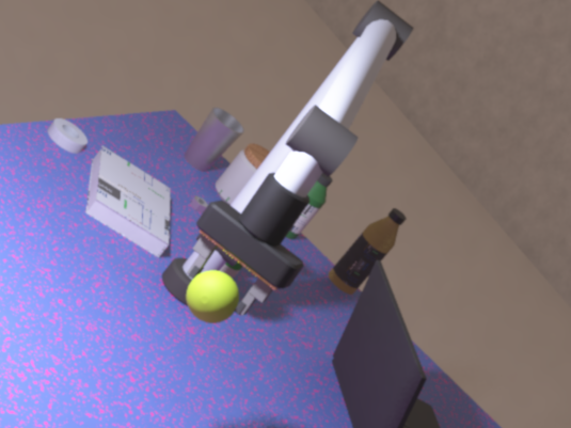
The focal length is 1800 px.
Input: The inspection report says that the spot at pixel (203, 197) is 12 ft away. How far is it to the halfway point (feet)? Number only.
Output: 6
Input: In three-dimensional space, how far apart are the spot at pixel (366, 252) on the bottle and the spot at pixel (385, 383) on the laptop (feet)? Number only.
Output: 2
